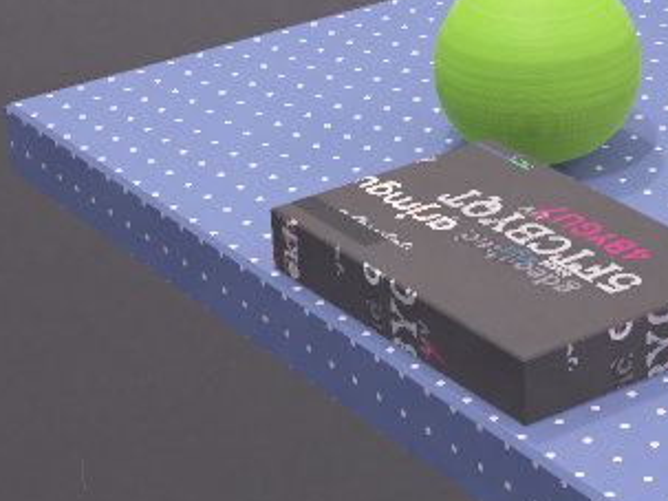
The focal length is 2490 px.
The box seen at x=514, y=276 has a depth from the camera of 0.734 m.
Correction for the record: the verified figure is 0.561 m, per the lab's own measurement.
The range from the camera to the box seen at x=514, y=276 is 0.561 m.
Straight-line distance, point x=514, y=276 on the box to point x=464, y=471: 0.046 m.
